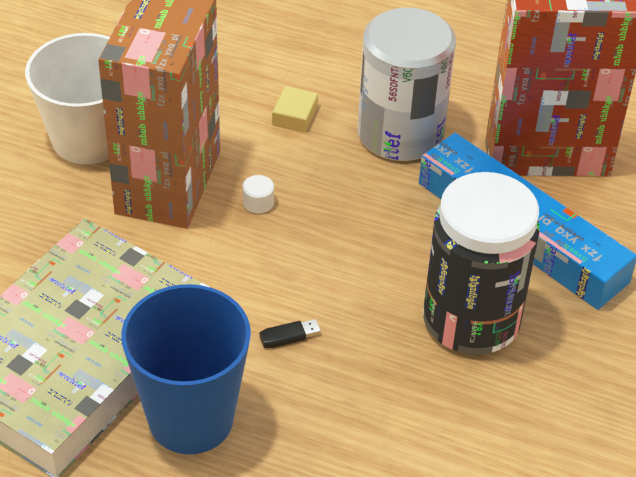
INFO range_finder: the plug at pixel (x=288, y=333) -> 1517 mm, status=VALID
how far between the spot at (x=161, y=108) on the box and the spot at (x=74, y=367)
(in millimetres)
274
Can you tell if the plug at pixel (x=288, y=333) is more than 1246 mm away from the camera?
Yes
